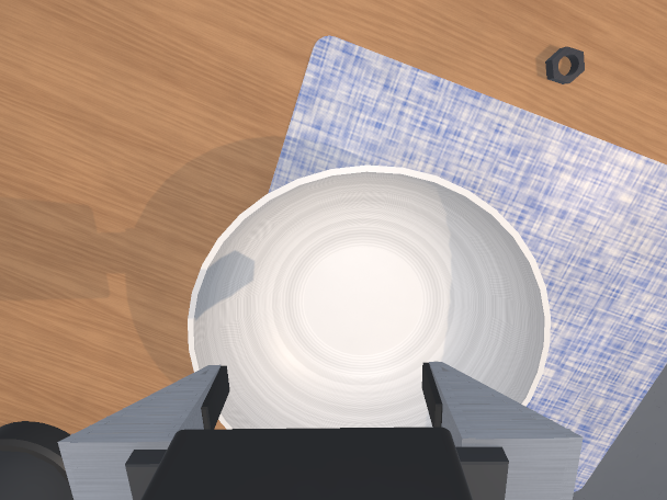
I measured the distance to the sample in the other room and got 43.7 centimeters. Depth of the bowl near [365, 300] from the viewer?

27.4 centimeters.

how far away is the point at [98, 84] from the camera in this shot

24.4 centimeters.

